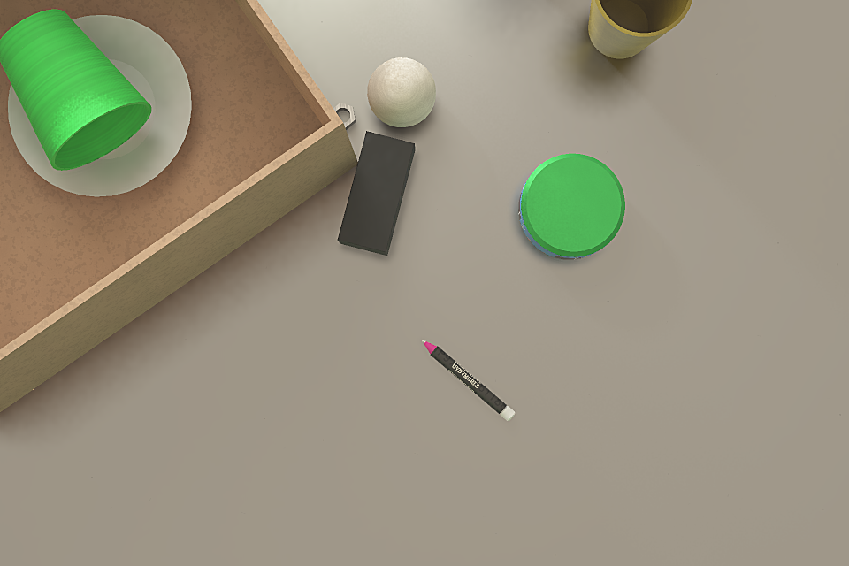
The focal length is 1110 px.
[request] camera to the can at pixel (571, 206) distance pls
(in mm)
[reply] 904
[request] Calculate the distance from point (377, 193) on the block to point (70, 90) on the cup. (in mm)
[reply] 250
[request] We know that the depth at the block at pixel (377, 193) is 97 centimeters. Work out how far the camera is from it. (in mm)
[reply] 970
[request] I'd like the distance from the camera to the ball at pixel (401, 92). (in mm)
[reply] 950
